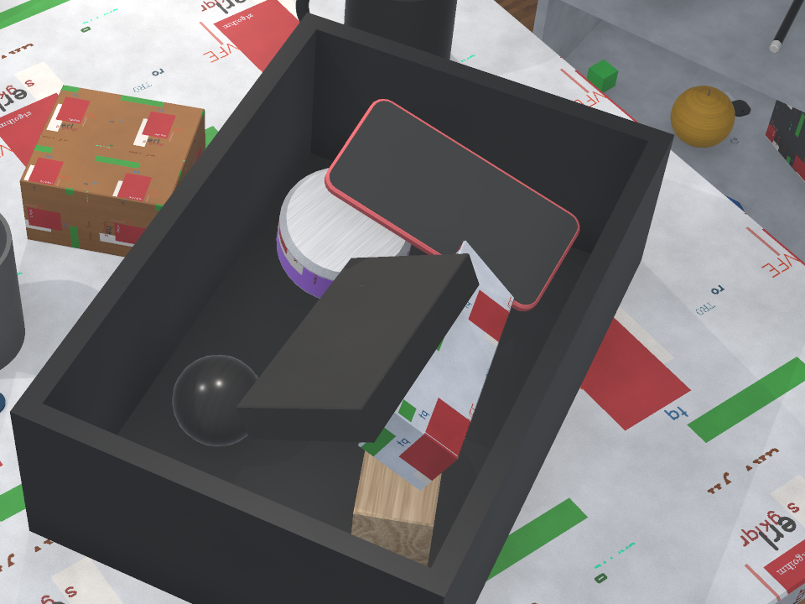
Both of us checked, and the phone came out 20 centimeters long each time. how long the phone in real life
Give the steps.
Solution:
True size: about 20.0 cm (your figure)
No estimate is needed, so the answer is 20.0 cm.
